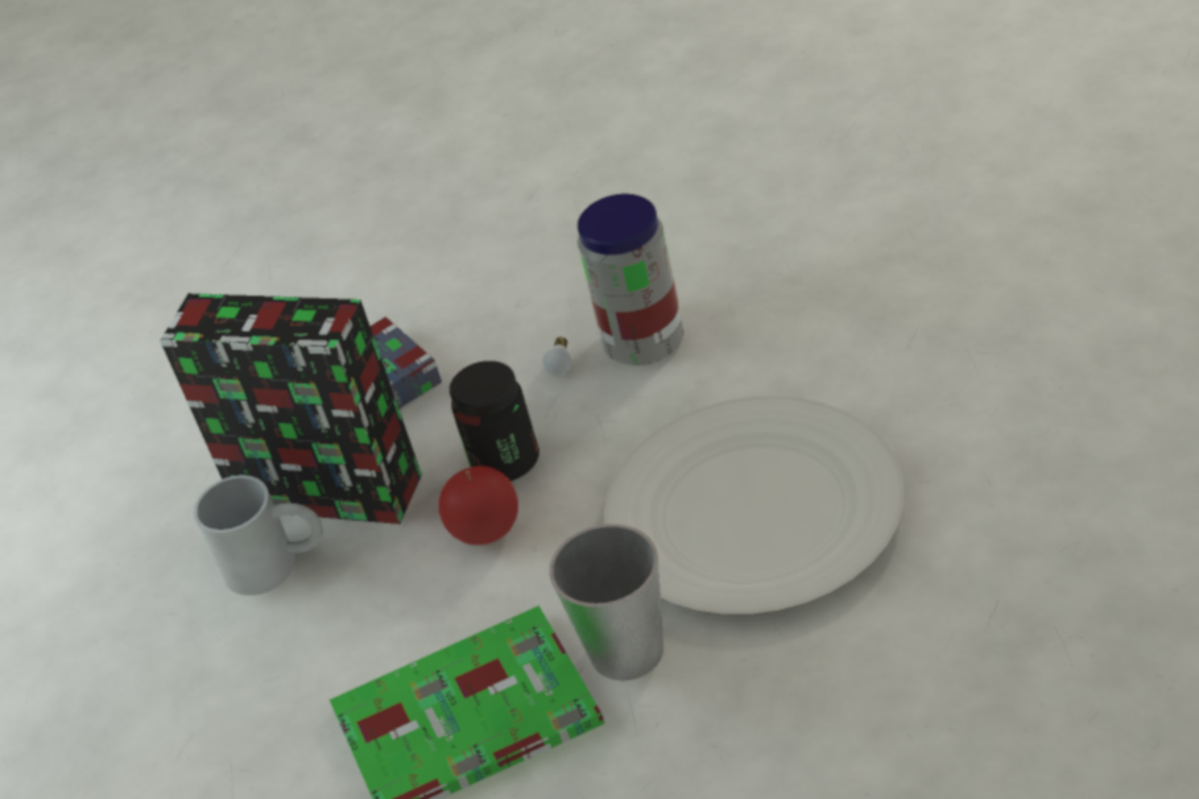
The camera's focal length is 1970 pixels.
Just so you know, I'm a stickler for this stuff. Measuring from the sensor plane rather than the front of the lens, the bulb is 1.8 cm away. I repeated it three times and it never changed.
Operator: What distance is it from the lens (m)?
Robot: Roughly 1.8 m. The 1.8 cm figure must have the wrong number or unit.
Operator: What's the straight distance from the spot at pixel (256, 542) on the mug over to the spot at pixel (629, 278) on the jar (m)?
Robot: roughly 0.4 m
